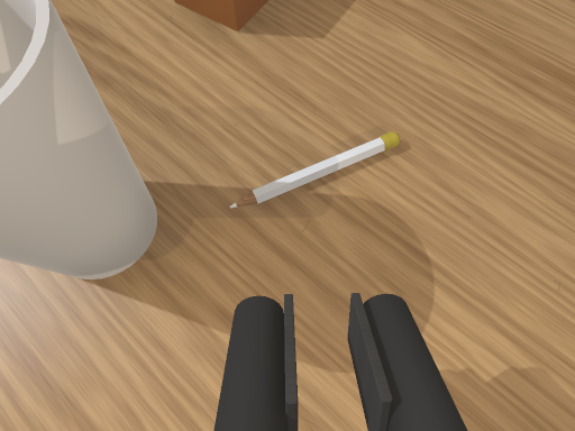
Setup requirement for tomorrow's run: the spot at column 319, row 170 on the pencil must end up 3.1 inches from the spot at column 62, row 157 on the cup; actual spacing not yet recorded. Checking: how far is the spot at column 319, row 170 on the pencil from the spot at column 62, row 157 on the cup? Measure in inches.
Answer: 4.4 inches.
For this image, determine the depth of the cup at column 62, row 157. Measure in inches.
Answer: 3.8 inches.
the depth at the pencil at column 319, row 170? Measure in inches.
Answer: 7 inches.
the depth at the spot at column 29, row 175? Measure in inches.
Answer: 3.5 inches.
